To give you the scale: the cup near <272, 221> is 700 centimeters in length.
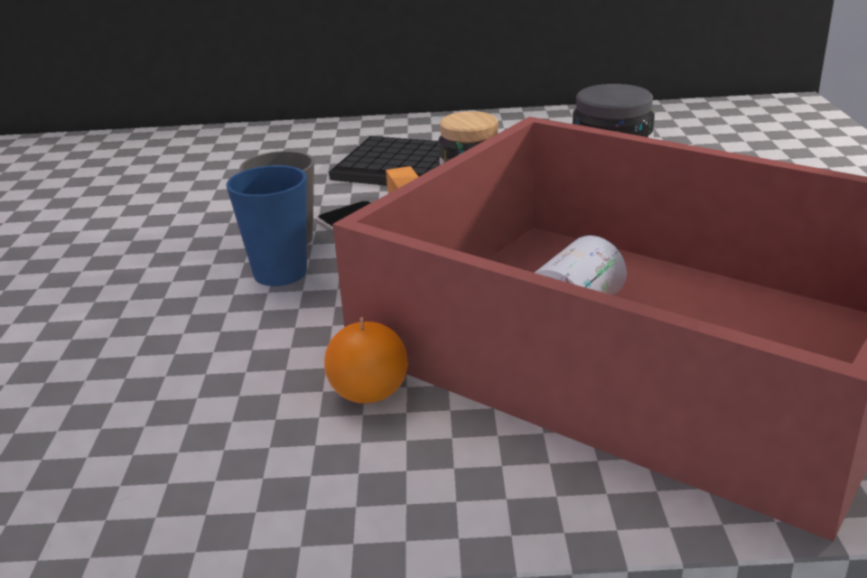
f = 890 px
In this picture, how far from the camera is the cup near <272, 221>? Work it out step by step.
700 centimeters can't be right, so I'll go by the picture.
Real size ≈ 11.8 cm
Endpoints: (265, 166), (269, 285)
Apparent size = √((269 − 265)² + (285 − 166)²) = 119 px
Distance = focal length × real size / apparent size = 890 × 11.8 / 119 = 88.3 cm
